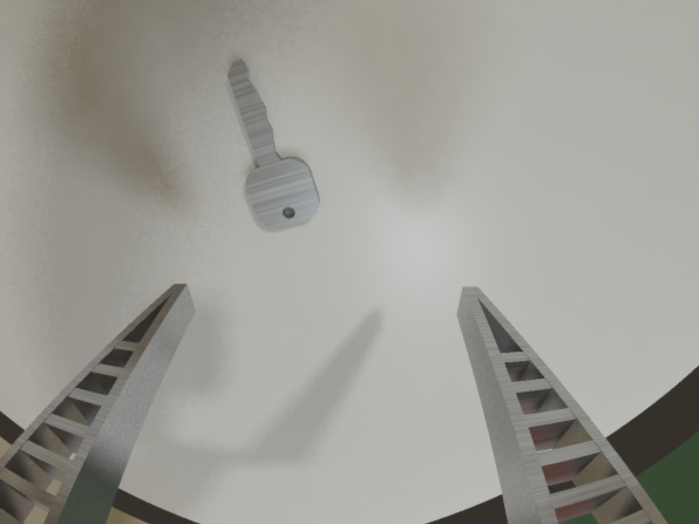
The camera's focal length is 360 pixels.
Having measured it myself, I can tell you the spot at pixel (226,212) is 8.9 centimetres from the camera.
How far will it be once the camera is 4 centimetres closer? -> That comes to 4.9 centimetres.
